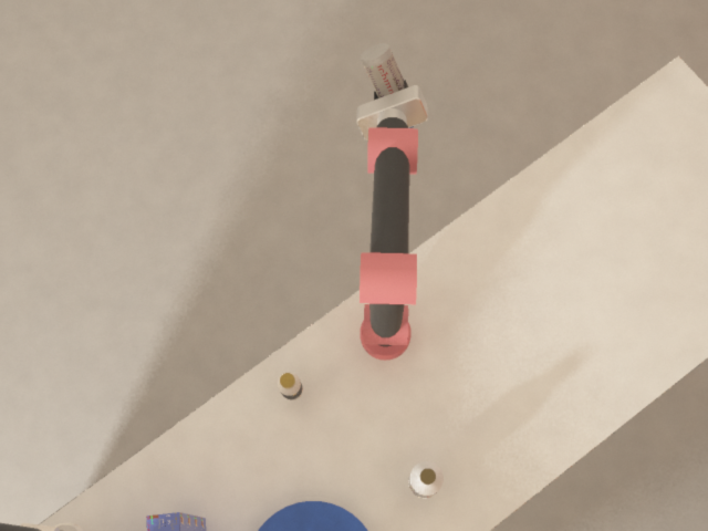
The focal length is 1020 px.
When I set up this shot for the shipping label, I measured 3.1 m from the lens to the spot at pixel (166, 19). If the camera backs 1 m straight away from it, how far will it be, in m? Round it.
4.1 m
